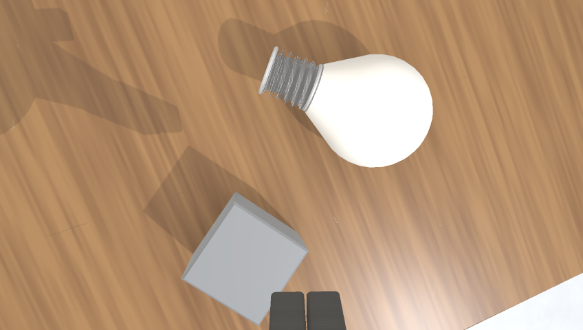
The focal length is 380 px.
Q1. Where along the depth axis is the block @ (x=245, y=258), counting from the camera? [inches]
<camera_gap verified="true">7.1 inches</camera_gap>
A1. 7.1 inches

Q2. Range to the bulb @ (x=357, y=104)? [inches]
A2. 6.9 inches

